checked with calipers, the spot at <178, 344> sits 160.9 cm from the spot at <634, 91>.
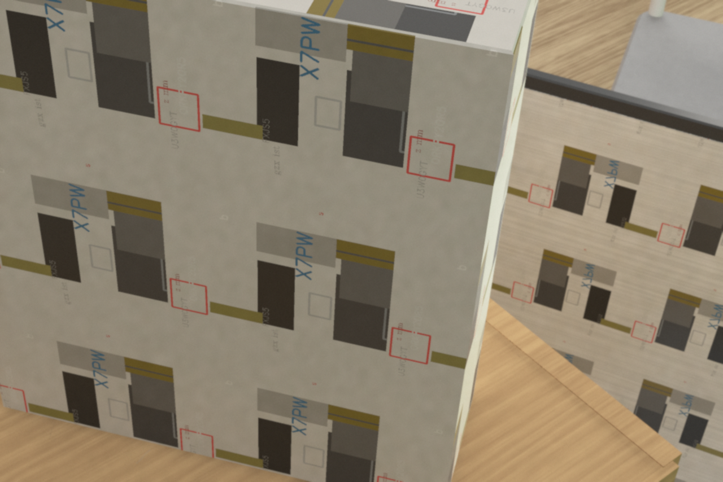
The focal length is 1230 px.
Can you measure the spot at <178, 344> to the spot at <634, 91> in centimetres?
160.9 cm.
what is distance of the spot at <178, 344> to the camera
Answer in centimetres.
About 39.2 cm.
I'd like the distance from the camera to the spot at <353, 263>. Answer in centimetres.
About 35.1 cm.
